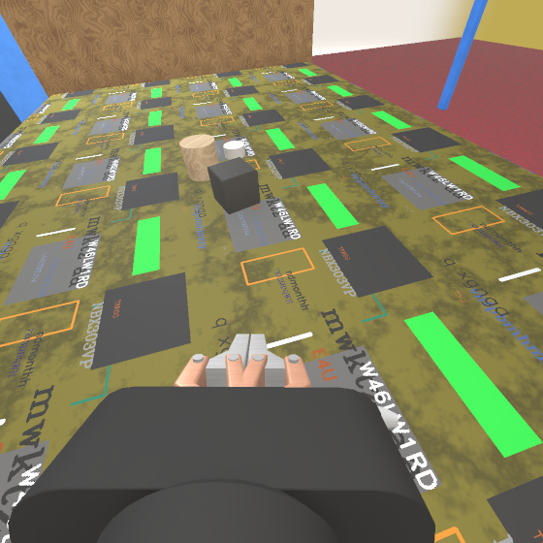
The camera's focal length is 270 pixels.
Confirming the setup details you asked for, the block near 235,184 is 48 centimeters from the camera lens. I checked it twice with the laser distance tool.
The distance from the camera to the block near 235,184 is 48 centimeters.
